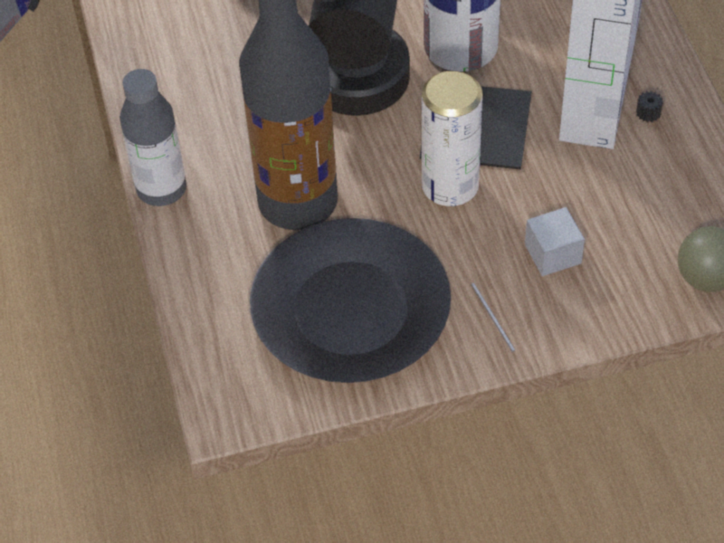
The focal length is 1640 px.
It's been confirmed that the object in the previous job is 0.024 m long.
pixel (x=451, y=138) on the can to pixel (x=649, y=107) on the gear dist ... 0.23 m.
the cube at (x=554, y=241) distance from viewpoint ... 1.45 m.
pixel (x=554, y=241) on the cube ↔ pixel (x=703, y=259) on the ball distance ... 0.13 m.
